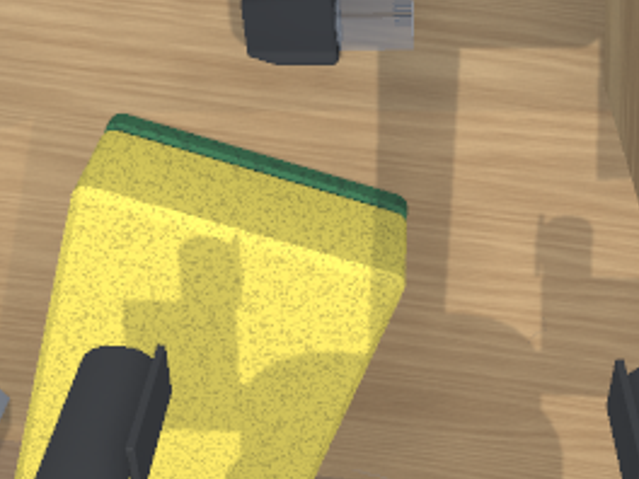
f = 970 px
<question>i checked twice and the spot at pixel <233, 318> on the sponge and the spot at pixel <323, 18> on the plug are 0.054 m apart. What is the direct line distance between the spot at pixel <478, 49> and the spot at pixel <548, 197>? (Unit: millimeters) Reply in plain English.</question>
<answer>The Euclidean distance from the spot at pixel <478, 49> to the spot at pixel <548, 197> measures 33 millimeters.</answer>
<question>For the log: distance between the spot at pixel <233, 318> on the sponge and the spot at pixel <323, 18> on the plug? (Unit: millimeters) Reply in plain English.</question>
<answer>A string stretched from the spot at pixel <233, 318> on the sponge to the spot at pixel <323, 18> on the plug would measure 54 millimeters.</answer>
